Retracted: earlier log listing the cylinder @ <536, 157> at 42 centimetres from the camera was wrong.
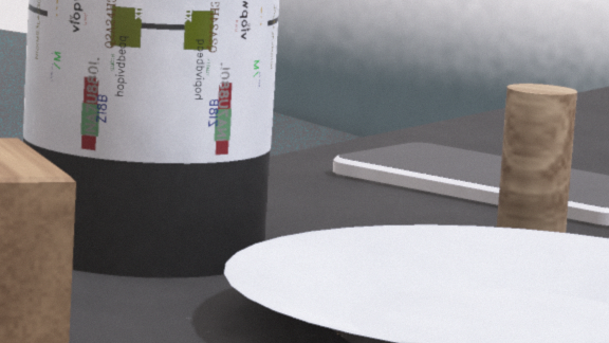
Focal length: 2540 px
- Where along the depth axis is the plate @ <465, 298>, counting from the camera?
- 85 centimetres
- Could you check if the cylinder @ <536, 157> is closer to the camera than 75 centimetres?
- no
